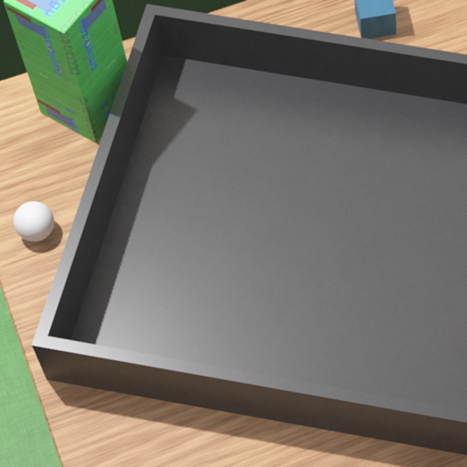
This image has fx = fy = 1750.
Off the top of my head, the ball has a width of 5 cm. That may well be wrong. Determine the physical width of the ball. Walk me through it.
Distance: about 172.8 cm
Endpoints: (13, 221), (54, 221)
Apparent size = 54 - 13 = 41 px
Real size = distance * apparent size / focal length = 172.8 * 41 / 1750 = 4.0 cm
